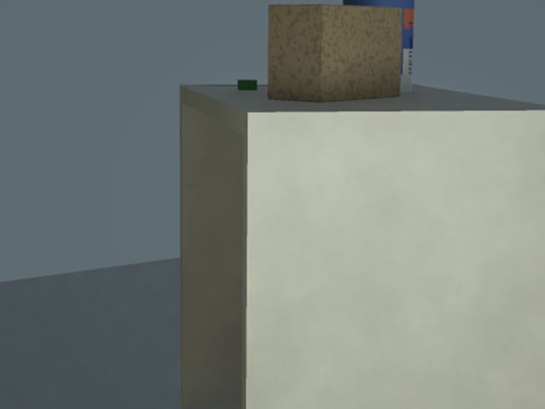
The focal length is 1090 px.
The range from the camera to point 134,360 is 170.3 inches.
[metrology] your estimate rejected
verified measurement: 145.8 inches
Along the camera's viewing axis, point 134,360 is 145.8 inches out.
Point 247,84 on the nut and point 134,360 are 118.1 inches apart.
